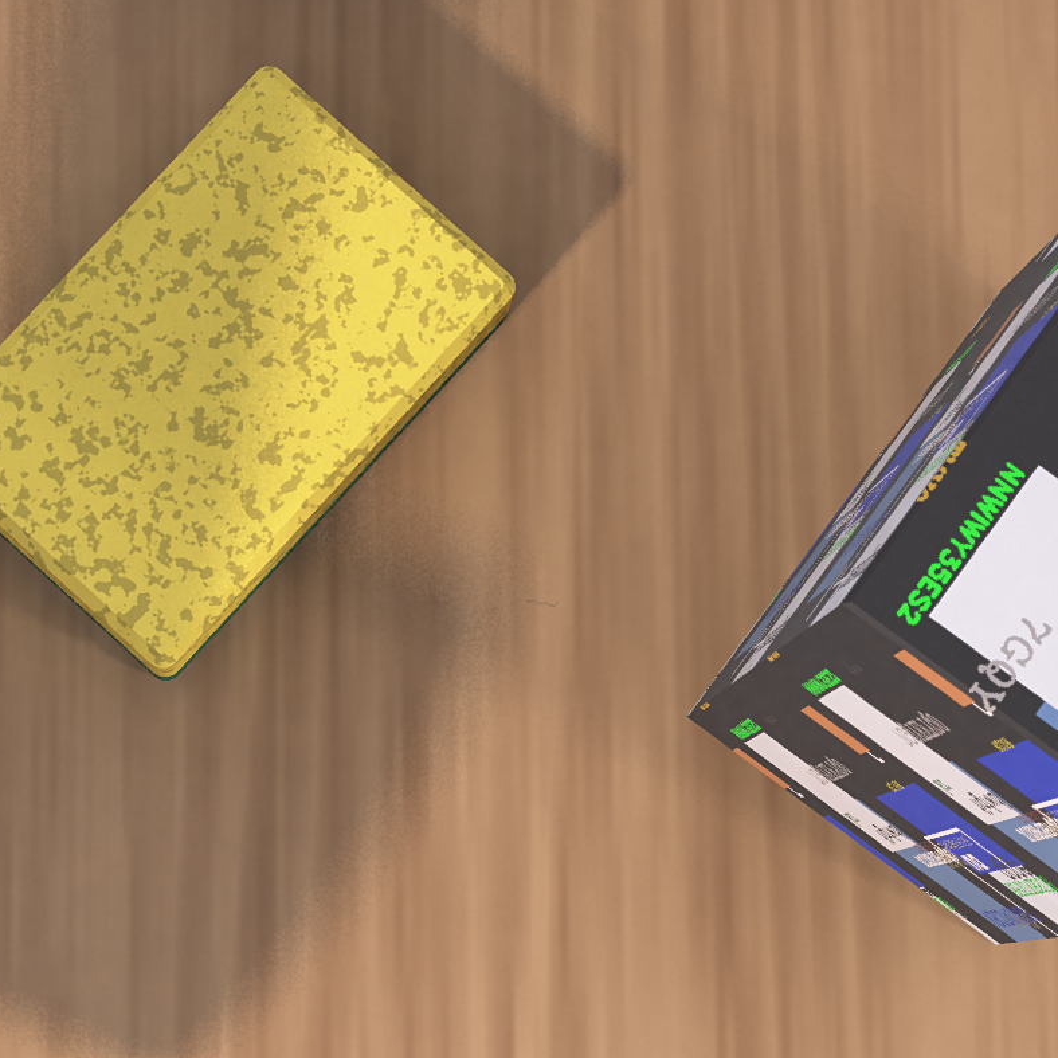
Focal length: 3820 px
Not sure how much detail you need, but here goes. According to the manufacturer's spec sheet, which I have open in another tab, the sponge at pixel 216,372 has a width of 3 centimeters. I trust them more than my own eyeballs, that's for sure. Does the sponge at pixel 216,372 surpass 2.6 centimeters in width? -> yes
